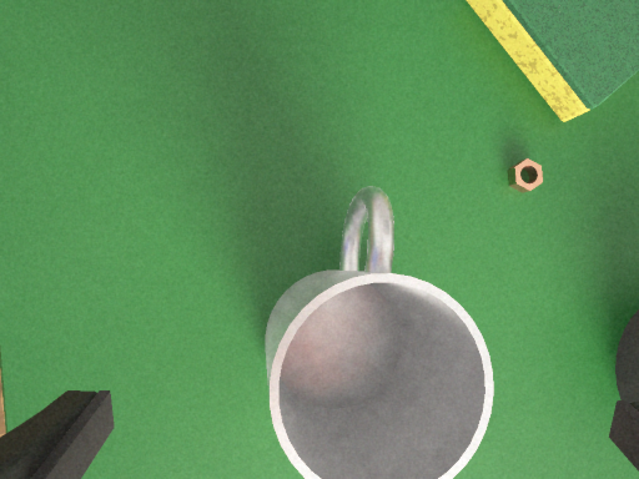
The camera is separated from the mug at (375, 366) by 25.2 centimetres.
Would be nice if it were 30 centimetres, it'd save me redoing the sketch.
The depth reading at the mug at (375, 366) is 25.2 centimetres.
